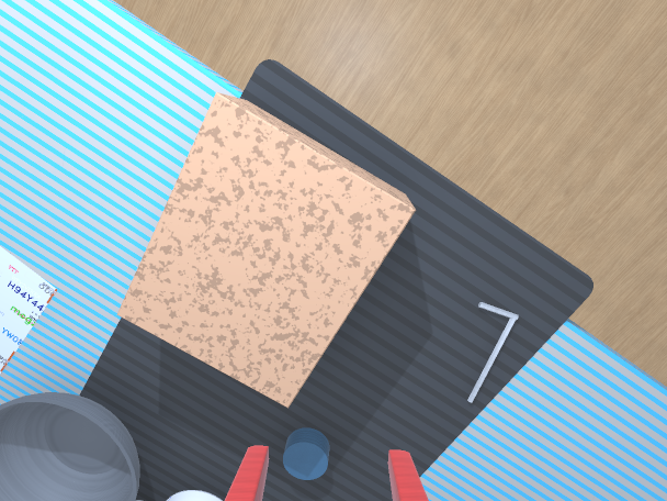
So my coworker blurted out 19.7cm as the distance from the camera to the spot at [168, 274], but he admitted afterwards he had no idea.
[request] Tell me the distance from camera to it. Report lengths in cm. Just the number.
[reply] 24.7
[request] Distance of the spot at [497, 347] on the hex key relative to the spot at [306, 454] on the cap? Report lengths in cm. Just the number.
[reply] 15.8
